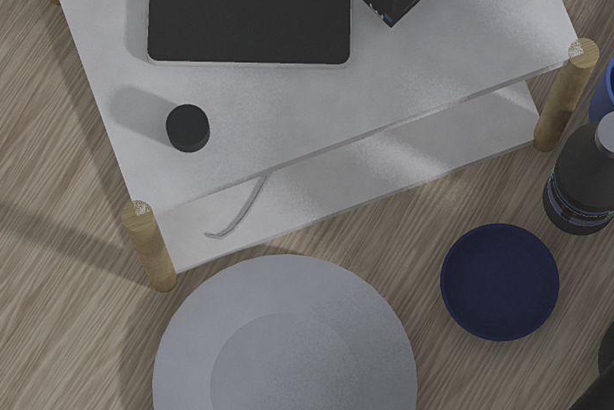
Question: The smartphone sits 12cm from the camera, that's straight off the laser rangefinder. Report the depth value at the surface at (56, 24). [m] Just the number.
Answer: 1.76

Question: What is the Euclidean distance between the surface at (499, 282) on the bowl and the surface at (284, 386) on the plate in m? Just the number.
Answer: 0.19

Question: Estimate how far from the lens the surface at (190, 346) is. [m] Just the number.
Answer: 1.7

